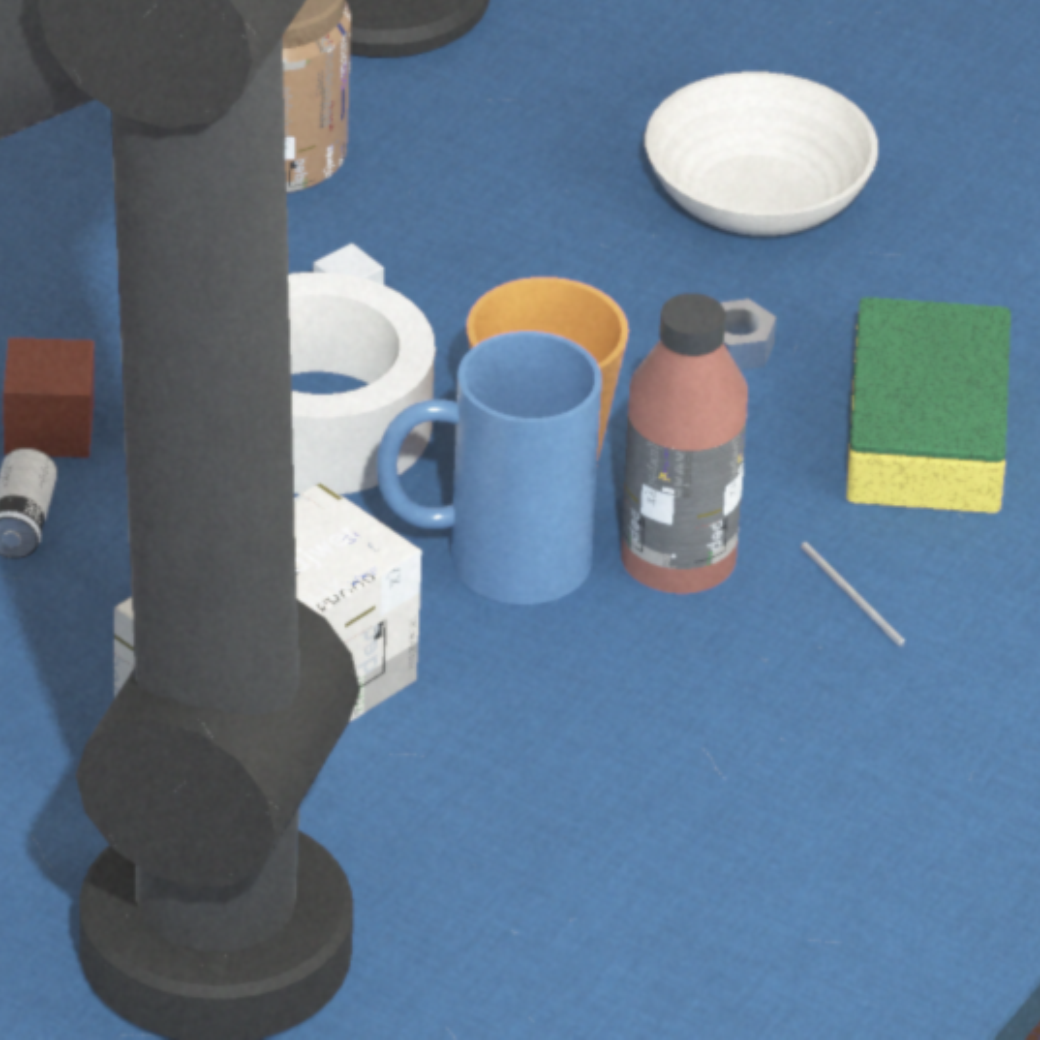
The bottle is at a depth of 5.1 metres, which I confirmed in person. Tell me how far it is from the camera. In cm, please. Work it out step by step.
Depth = 510.0 cm (as stated)
No estimate is needed, so the answer is 510.0 cm.
